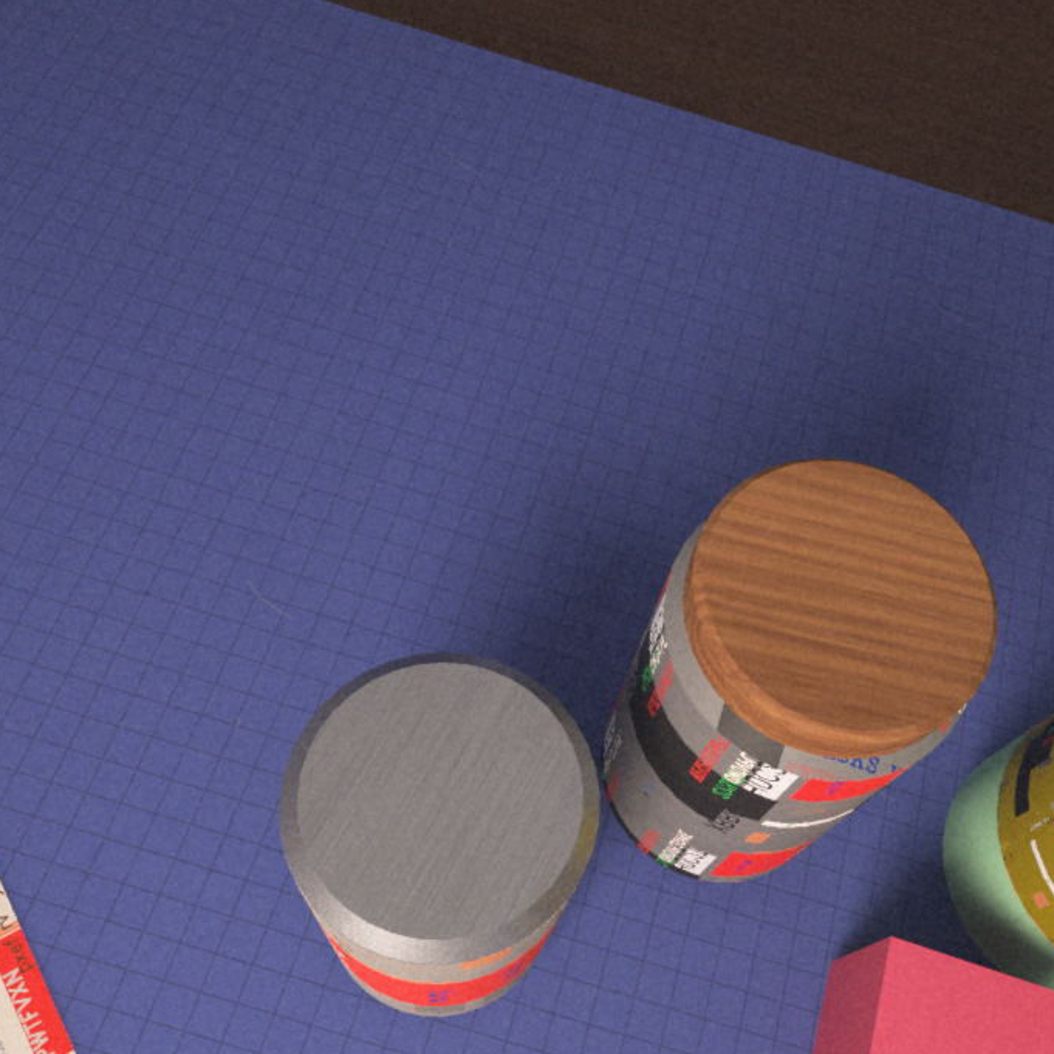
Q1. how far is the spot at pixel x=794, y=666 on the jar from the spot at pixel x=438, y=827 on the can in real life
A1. roughly 80 millimetres

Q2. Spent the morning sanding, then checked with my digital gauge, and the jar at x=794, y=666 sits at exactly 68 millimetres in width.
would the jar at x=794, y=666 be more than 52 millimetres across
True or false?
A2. true

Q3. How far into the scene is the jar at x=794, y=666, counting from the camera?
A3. The camera is 237 millimetres from the jar at x=794, y=666.

